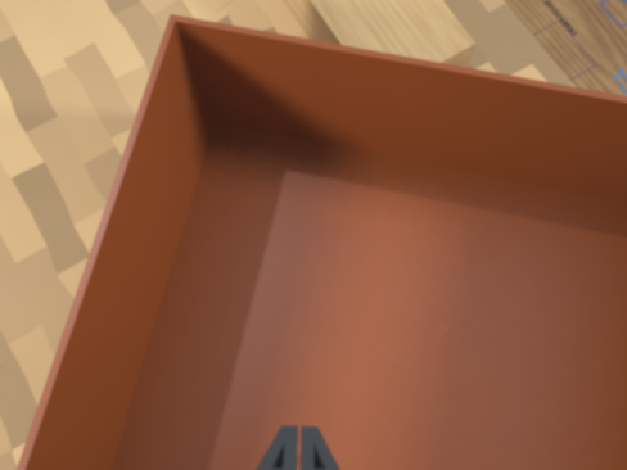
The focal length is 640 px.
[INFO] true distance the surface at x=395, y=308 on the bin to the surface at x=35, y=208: 7.3 inches
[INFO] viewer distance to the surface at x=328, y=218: 12.3 inches
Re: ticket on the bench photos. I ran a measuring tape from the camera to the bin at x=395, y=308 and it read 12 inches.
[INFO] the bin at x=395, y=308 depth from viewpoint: 12 inches
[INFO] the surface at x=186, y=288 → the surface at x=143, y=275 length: 1.4 inches
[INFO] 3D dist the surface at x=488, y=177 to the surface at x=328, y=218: 3.3 inches
